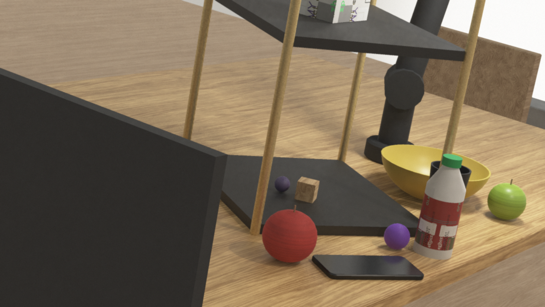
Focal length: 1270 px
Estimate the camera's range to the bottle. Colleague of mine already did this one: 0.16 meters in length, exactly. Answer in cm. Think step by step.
Actual size = 16.0 cm (as stated)
Opposite edges: (430, 258), (453, 154)
Size in the image = √((453 − 430)² + (258 − 154)²) = 107 px
Distance = focal length × actual size / size in the image = 1270 × 16.0 / 107 = 189.9 cm
